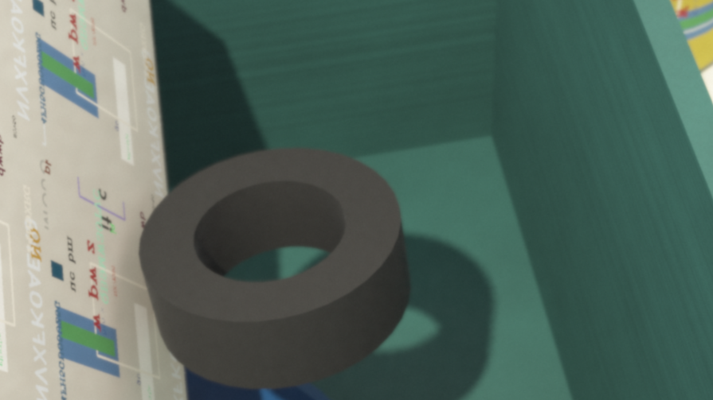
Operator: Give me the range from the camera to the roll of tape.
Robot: 33.4 cm
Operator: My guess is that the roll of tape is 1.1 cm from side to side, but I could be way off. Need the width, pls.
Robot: 5.3 cm
